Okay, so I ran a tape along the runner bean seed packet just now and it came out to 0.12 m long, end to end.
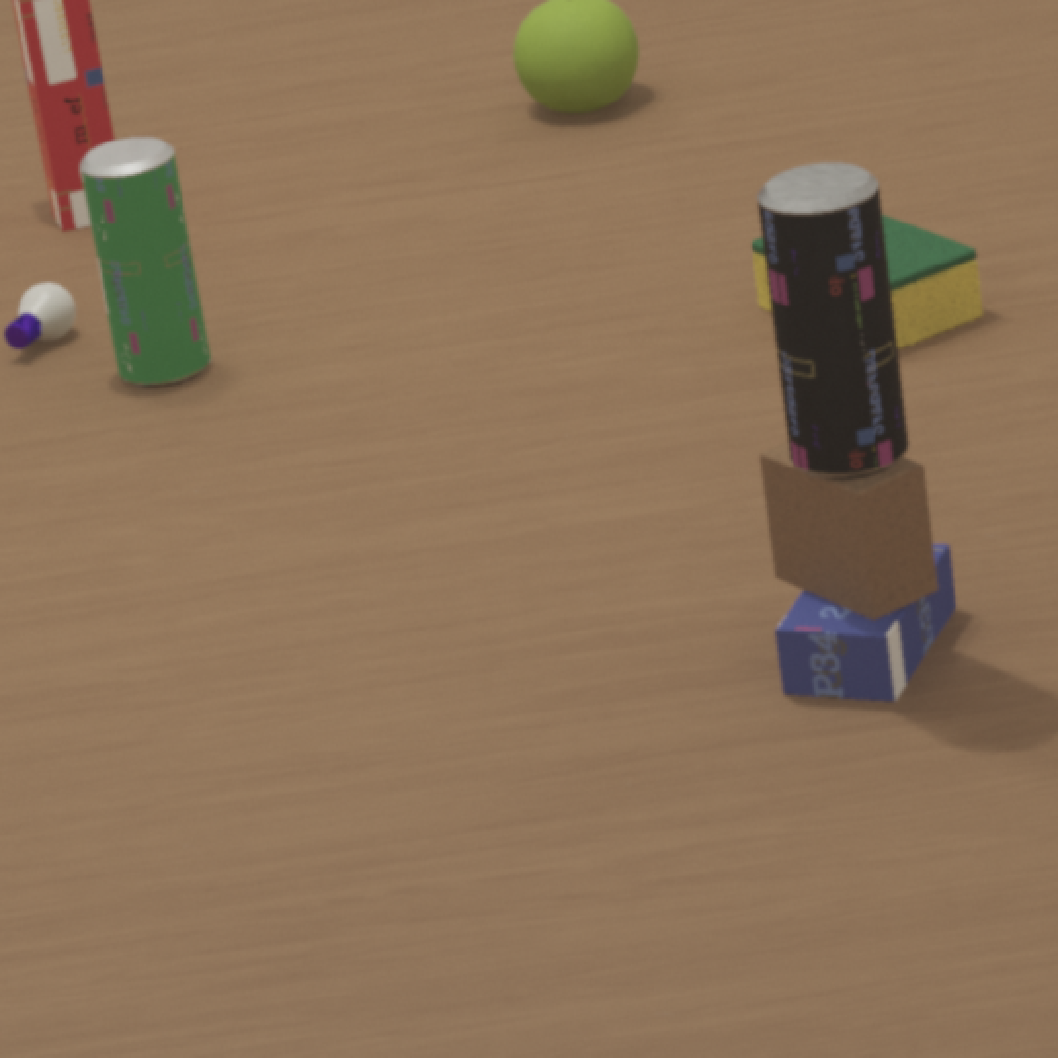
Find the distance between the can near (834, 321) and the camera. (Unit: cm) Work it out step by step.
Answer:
Real size ≈ 14.1 cm
Edges: (815, 164), (850, 478)
Size in pixels = √((850 − 815)² + (478 − 164)²) = 316 px
Focal length ≈ 4170 px
Depth = focal length × real size ÷ size in pixels = 4170 × 14.1 ÷ 316 = 186.1 cm
